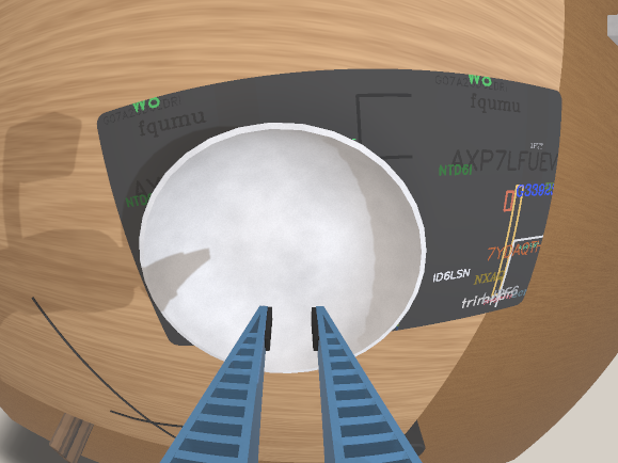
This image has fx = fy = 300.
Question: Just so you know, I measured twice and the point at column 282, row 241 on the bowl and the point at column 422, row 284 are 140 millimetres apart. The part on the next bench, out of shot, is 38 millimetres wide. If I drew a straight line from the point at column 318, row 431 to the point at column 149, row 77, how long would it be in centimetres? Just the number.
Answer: 48.8

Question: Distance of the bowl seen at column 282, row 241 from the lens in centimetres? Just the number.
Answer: 23.3

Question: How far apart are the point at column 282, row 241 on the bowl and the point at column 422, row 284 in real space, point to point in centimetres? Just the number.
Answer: 14

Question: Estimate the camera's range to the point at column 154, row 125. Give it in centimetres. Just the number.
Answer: 19.2

